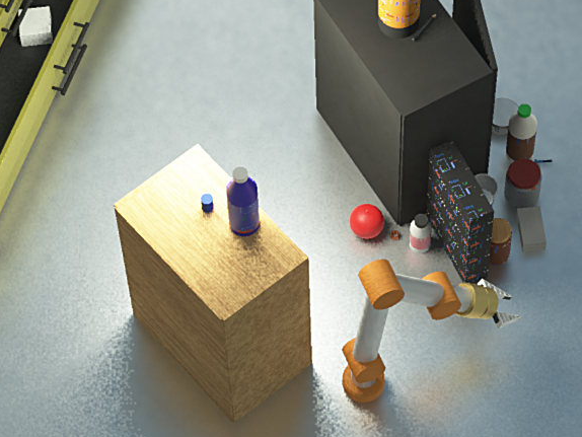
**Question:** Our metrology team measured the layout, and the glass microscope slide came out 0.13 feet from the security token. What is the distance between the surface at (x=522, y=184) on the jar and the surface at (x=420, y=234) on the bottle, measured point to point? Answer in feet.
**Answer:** 0.9 feet or so.

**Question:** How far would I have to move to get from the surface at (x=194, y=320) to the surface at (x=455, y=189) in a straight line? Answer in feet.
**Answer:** About 2.1 feet apart.

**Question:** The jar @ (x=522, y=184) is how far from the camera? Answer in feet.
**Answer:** 16.9 feet.

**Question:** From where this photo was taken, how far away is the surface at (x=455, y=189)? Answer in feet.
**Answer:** 16.1 feet or so.

